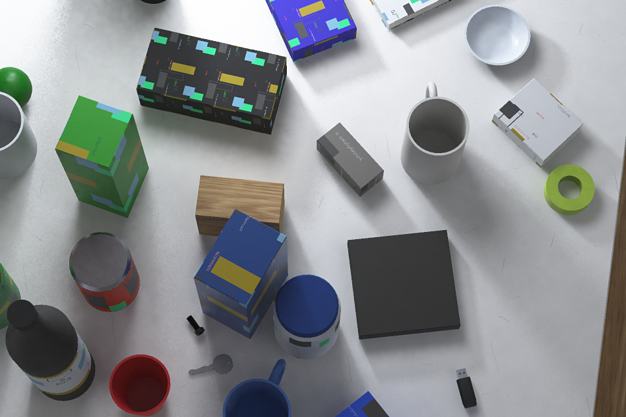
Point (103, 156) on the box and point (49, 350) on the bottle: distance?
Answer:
Approximately 0.24 m.
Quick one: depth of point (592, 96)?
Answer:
About 1.96 m.
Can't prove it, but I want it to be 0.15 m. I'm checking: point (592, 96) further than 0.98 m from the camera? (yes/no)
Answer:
Yes.
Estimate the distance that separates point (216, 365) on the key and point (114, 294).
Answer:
Somewhere around 0.16 m.
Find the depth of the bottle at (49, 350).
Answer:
Around 1.63 m.
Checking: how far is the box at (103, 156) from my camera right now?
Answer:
About 1.72 m from the camera.
